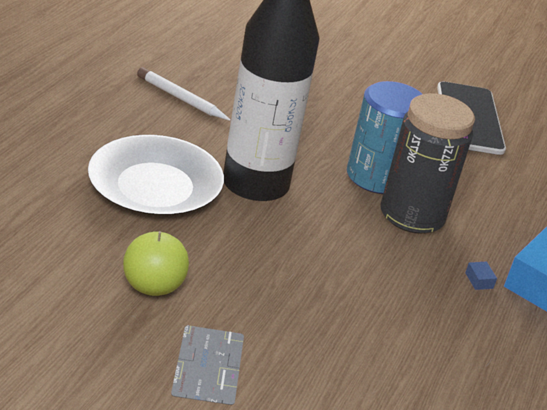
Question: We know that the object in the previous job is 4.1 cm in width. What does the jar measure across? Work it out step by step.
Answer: Depth ~ 106.0 cm
Endpoints: (393, 154), (460, 173)
Apparent span = sqrt((460 - 393)**2 + (173 - 154)**2) = 70 px
Focal length ~ 1010 px
Physical span = depth * apparent span / focal length = 106.0 * 70 / 1010 = 7.3 cm
